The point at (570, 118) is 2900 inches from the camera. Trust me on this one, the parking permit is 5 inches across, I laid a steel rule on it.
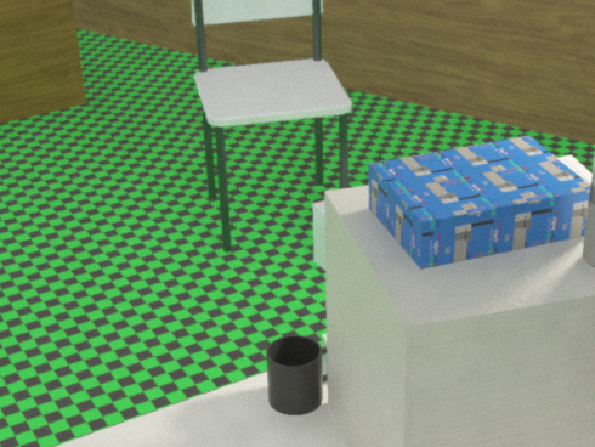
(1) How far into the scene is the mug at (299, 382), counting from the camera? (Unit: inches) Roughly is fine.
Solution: Approximately 60 inches
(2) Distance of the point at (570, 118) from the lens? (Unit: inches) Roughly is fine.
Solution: I think there's been a mix-up: it looks like 164 inches, not 2900 inches.
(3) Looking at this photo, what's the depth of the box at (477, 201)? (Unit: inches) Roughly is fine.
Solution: Approximately 49 inches
